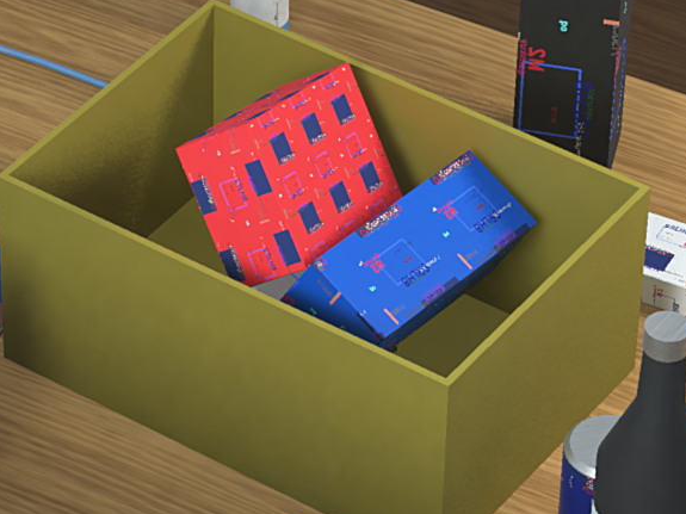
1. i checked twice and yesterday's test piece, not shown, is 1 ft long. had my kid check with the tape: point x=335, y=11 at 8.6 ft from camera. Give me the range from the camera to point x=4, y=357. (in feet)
7.8 ft
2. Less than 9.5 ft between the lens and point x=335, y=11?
yep
